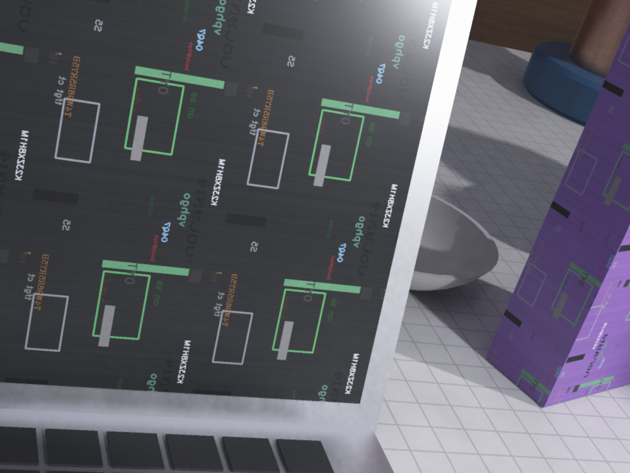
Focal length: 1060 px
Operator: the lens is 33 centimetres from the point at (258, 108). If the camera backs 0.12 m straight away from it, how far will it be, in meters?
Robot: 0.45 m
